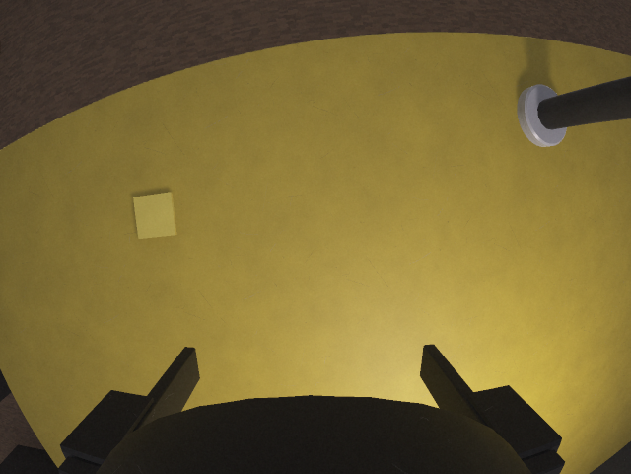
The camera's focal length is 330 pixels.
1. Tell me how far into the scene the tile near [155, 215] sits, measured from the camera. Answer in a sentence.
The tile near [155, 215] sits about 35.7cm away.
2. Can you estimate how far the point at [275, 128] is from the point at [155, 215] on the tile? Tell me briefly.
17.4cm
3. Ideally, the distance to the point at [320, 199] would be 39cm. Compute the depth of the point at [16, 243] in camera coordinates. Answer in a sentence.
That's 34.9cm.
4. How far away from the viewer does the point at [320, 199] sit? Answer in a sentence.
The camera is 37.3cm from the point at [320, 199].
